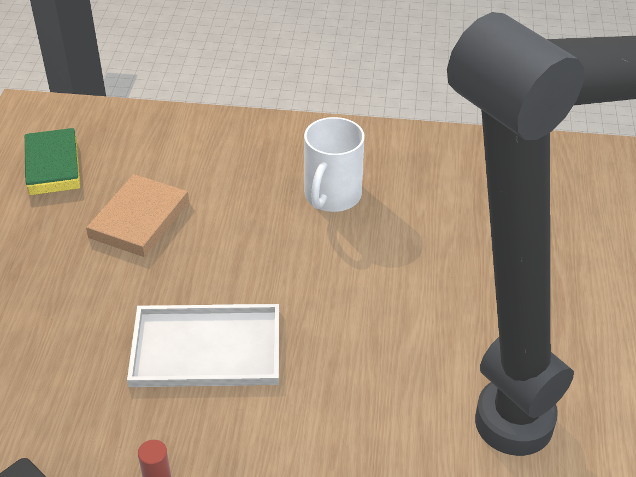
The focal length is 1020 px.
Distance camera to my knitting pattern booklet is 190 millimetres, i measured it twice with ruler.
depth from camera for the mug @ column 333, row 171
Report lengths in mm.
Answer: 1315
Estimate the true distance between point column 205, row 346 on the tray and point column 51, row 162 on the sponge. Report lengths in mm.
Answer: 383
